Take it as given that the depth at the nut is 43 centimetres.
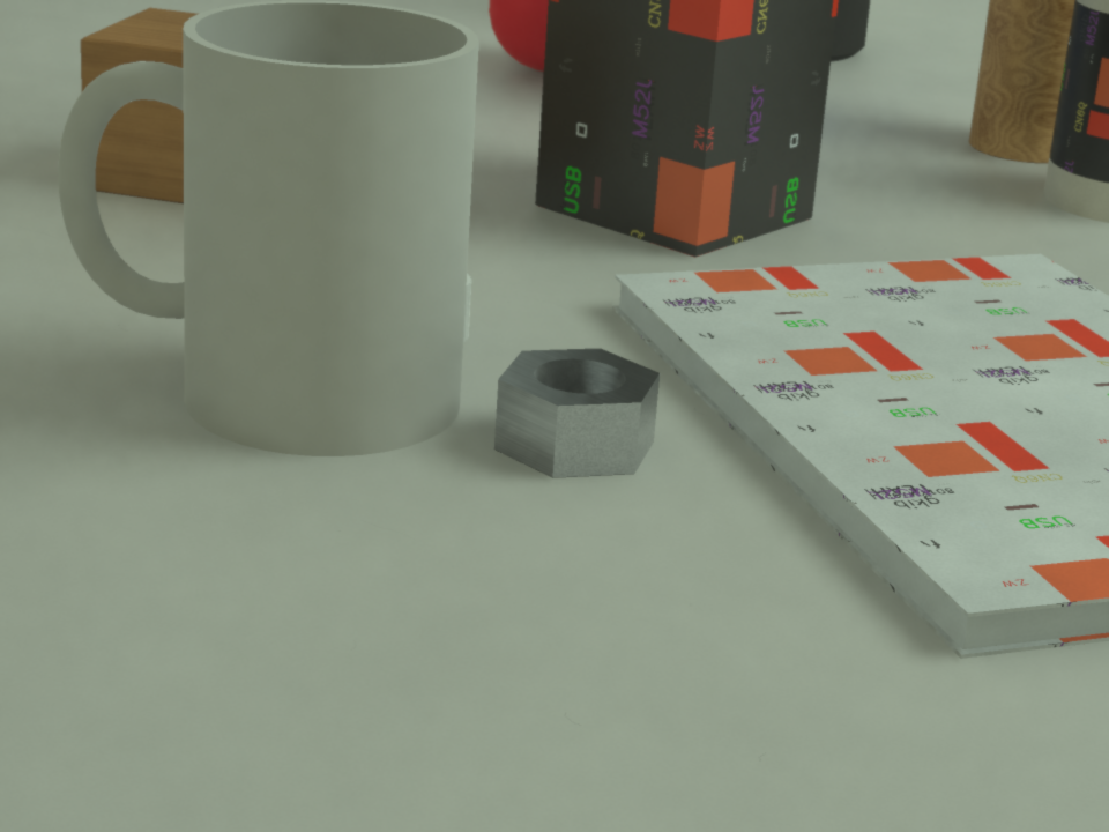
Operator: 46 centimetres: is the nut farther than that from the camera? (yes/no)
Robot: no
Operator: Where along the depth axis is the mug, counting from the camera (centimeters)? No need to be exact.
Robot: 42 centimetres
